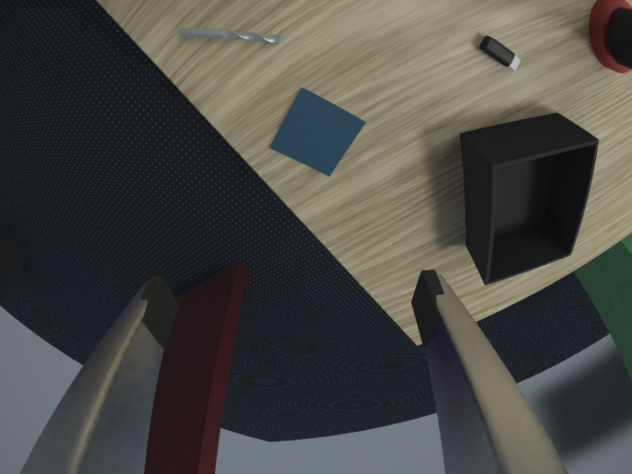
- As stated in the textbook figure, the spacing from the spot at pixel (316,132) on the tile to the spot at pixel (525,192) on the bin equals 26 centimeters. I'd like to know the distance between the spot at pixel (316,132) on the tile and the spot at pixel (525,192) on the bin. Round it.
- 26 centimeters
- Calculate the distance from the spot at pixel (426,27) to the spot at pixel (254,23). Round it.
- 14 centimeters
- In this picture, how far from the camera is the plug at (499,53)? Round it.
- 19 centimeters
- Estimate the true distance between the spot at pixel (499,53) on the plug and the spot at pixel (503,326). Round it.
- 243 centimeters
